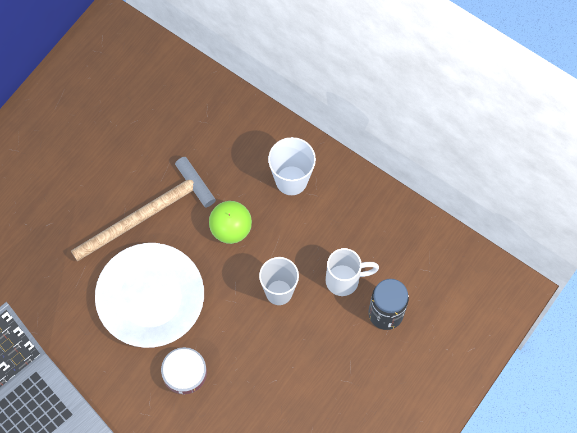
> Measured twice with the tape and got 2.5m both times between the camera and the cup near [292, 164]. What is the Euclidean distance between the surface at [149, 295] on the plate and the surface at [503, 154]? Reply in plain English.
Between the surface at [149, 295] on the plate and the surface at [503, 154], the distance is 0.69m.
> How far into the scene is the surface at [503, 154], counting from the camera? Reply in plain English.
The distance between the lens and the surface at [503, 154] is 2.28m.
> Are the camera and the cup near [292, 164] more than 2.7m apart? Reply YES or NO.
NO
